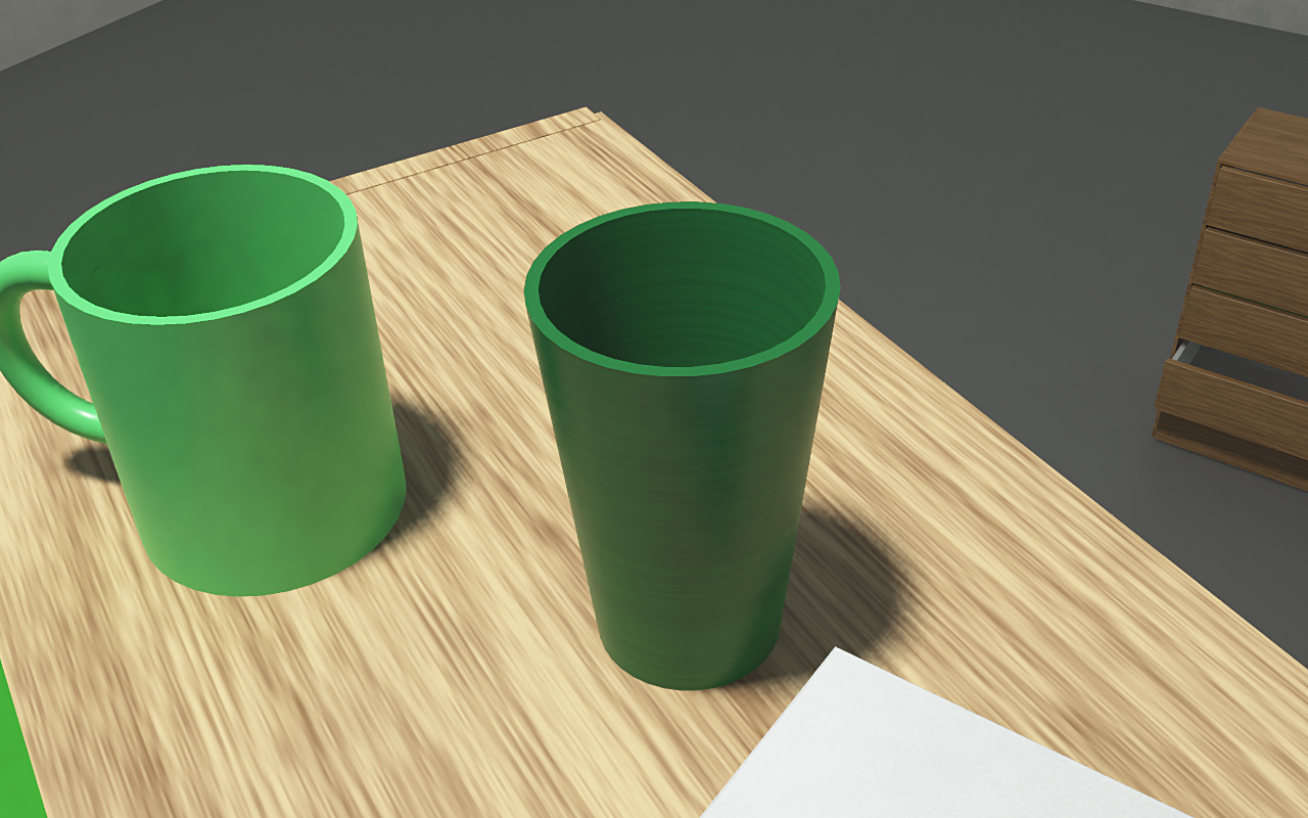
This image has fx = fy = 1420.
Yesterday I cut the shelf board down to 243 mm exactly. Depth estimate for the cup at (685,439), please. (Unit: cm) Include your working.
Physical size: about 5.6 cm
Opposite edges: (552, 420), (808, 466)
Size in the image = sqrt((808 - 552)^2 + (466 - 420)^2) = 260 px
Distance = focal length * physical size / size in the image = 1420 * 5.6 / 260 = 30.6 cm
